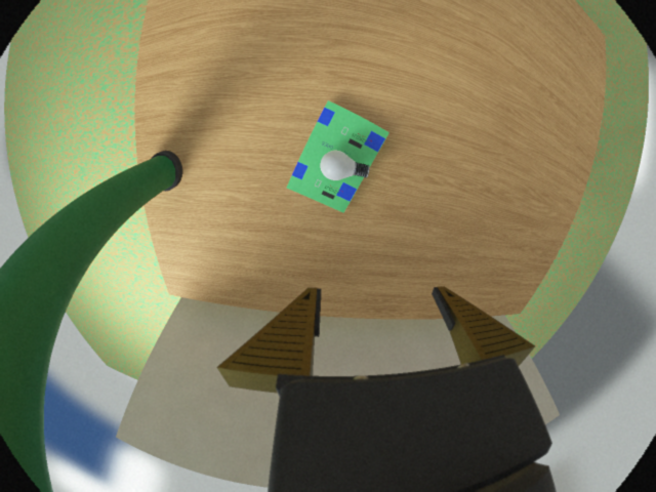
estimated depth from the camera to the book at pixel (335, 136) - 15.3 in.
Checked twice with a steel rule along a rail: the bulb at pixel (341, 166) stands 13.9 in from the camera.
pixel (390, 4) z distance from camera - 9.7 in.
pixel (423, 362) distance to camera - 23.4 in.
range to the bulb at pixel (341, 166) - 13.9 in.
